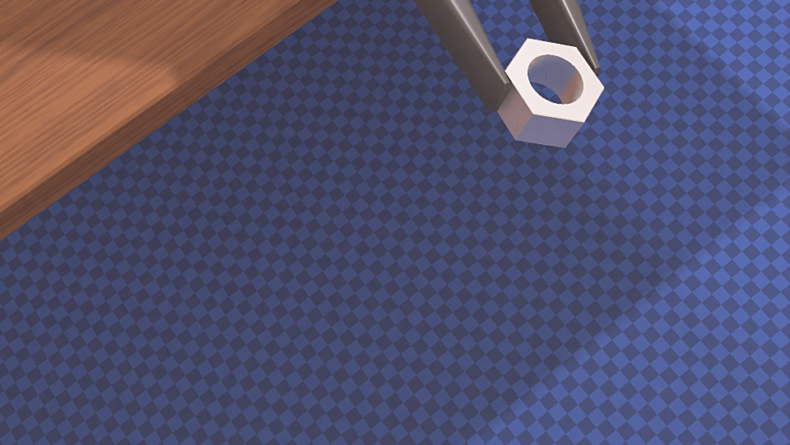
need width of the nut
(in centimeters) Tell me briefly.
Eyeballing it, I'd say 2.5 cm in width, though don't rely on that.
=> About 3.1 centimeters across.
